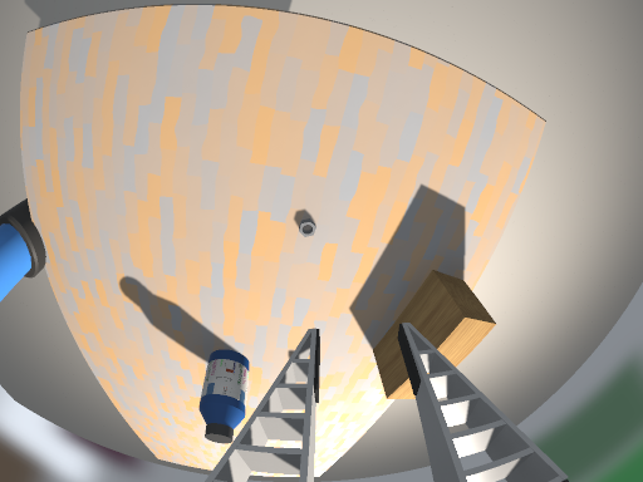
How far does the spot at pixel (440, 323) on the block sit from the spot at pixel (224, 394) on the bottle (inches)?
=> 9.1
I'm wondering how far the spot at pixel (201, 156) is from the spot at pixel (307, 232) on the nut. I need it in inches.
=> 4.2
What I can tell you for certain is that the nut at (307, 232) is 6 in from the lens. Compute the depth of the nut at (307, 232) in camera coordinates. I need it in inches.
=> 6
